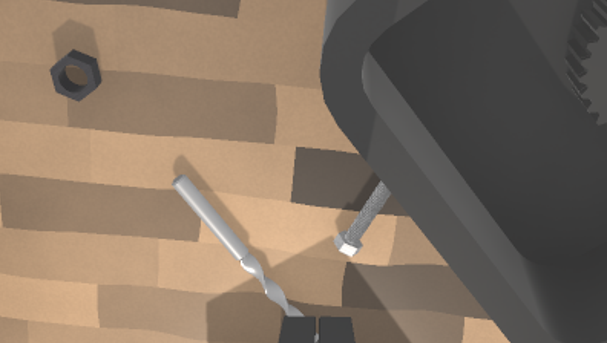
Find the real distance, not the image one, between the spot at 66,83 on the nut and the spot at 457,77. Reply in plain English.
Straight-line distance, the spot at 66,83 on the nut to the spot at 457,77: 9 cm.
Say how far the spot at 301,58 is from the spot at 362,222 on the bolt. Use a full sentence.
The direct distance between the spot at 362,222 on the bolt and the spot at 301,58 works out to 4.3 cm.
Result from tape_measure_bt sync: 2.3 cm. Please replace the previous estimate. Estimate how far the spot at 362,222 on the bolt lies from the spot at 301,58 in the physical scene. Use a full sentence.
The segment joining the spot at 362,222 on the bolt and the spot at 301,58 has a length of 2.3 cm.
